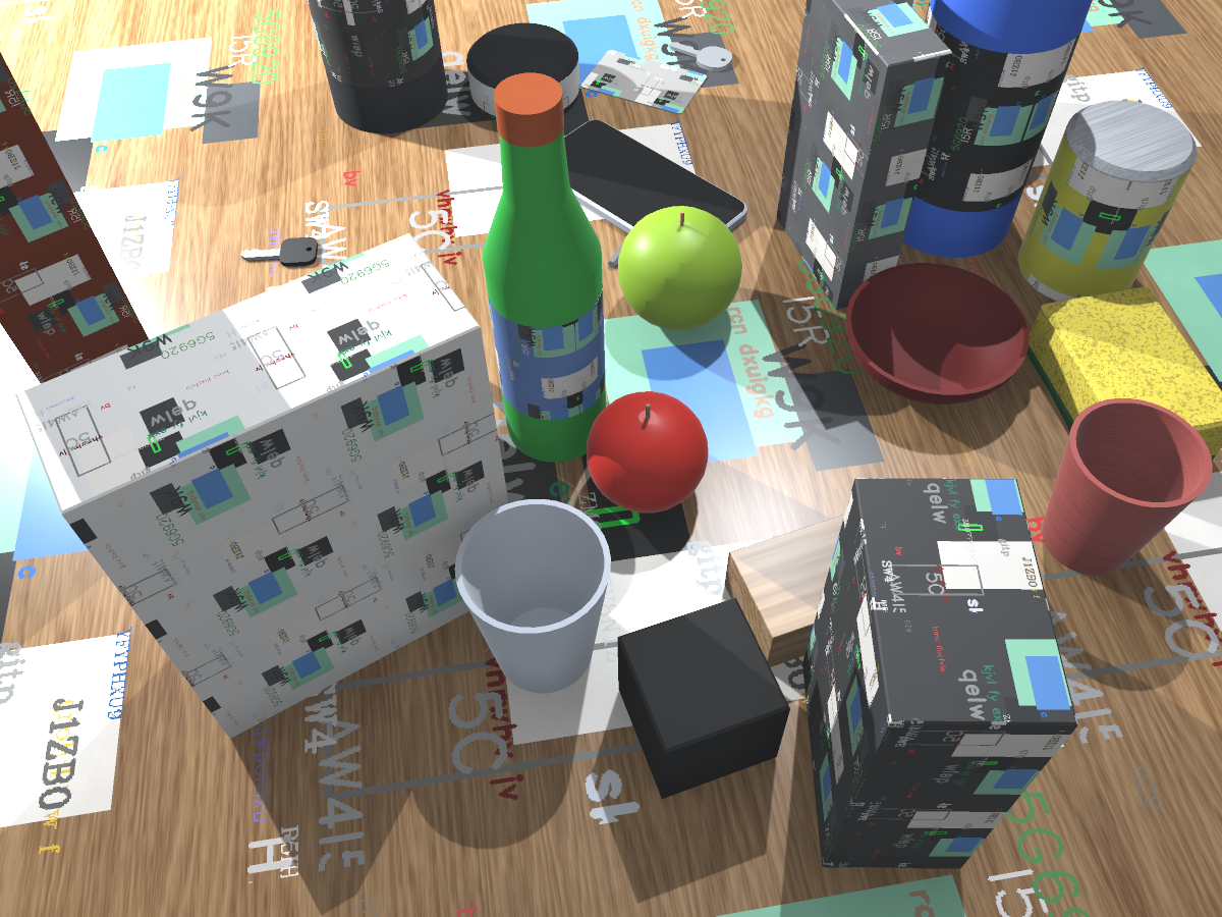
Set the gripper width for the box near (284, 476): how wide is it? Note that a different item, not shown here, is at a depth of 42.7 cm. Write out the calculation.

Distance ≈ 44.9 cm
Opposite edges: (106, 572), (493, 414)
Span in the image = sqrt((493 - 106)^2 + (572 - 414)^2) = 418 px
Focal length ≈ 1100 px
Real span = distance * span in the image / focal length = 44.9 * 418 / 1100 = 17.1 cm
